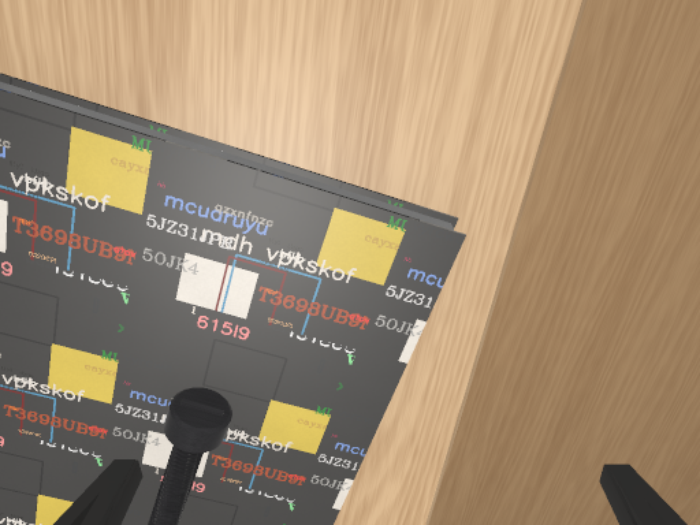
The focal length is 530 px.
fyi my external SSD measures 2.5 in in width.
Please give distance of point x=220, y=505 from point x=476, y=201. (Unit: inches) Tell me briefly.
They're about 5.6 in apart.
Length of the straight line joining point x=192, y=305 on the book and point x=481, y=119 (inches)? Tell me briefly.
I get 3.9 in.
